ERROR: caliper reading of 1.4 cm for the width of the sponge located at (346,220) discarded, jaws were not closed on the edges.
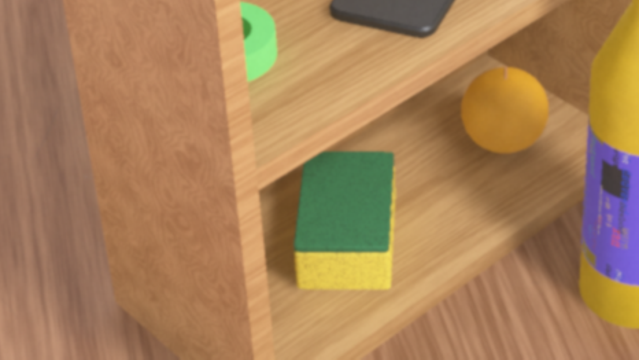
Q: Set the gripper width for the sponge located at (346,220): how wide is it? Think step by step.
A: Distance ≈ 114.1 cm
Endpoints: (297, 218), (393, 220)
Apparent size = √((393 - 297)² + (220 - 218)²) = 96 px
Focal length ≈ 1700 px
Actual size = distance · apparent size / focal length = 114.1 · 96 / 1700 = 6.4 cm
